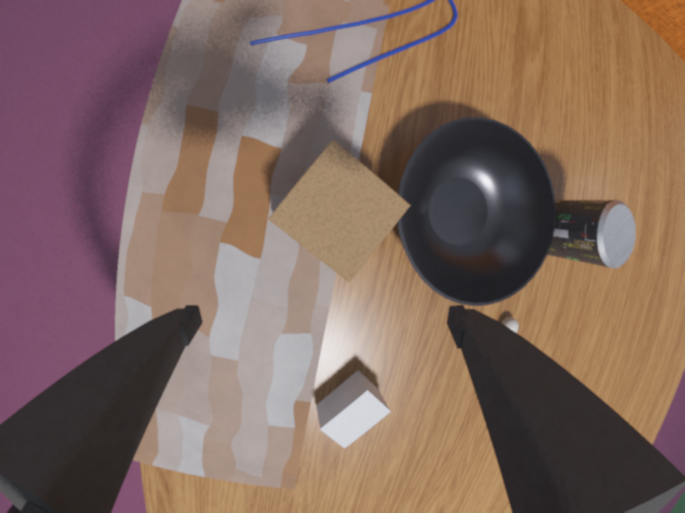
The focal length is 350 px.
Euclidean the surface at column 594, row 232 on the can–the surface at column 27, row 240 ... 136.9 cm.
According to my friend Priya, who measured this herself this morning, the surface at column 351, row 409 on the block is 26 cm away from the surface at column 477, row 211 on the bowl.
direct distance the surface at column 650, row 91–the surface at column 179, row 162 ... 77 cm.
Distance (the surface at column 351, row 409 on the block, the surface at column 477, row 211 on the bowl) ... 26 cm.
